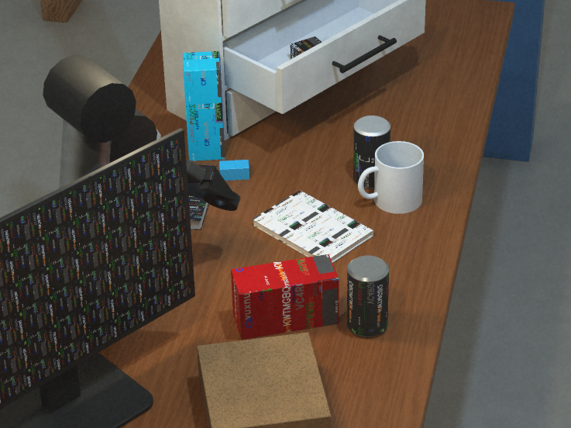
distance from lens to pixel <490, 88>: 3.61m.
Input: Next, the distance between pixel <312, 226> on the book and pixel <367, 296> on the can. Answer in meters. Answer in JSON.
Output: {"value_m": 0.35}
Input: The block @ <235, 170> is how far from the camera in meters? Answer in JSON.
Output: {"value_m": 3.32}
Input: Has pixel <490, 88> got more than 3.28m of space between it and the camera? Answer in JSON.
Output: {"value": true}
